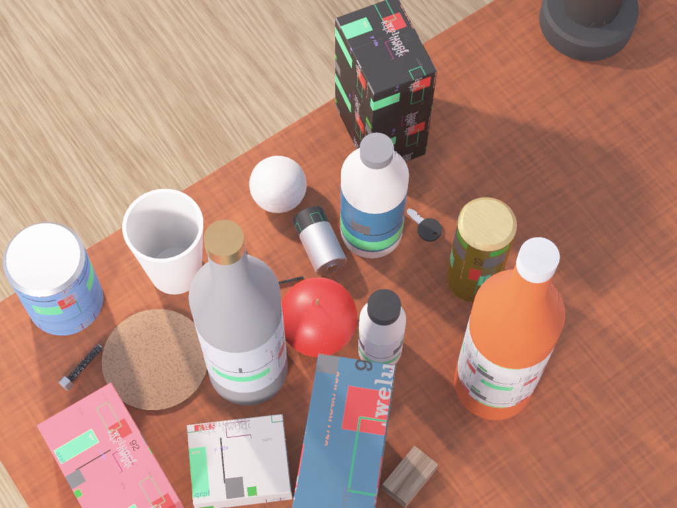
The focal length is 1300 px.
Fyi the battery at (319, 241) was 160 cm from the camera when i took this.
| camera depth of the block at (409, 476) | 150.1 cm |
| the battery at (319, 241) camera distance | 160 cm |
